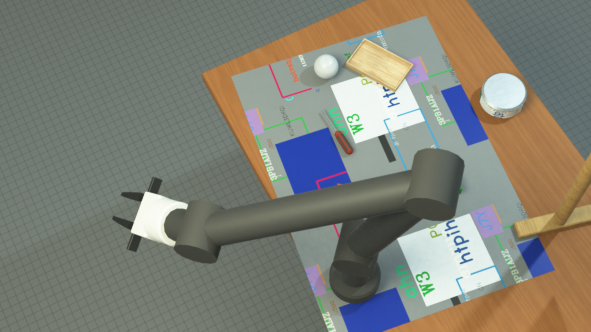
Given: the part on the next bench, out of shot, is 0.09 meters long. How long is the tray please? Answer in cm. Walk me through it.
Distance ≈ 183.0 cm
Edge pixels: (354, 51), (404, 78)
Apparent size = sqrt((404 - 354)^2 + (78 - 51)^2) = 57 px
Focal length ≈ 940 px
True size = distance * apparent size / focal length = 183.0 * 57 / 940 = 11.1 cm
